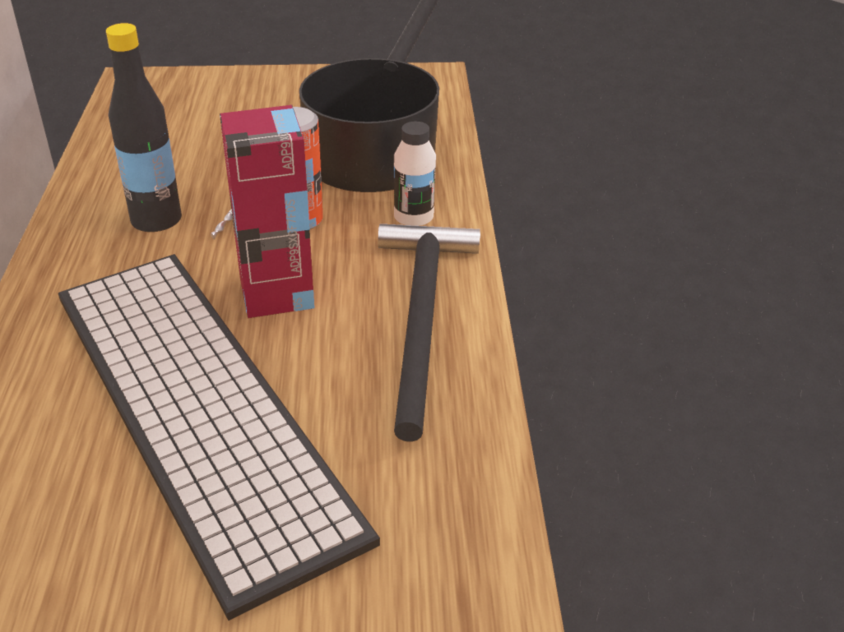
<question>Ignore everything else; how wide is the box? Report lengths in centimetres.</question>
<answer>7.2</answer>
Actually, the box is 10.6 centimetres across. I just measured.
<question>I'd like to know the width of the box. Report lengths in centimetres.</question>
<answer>10.6</answer>
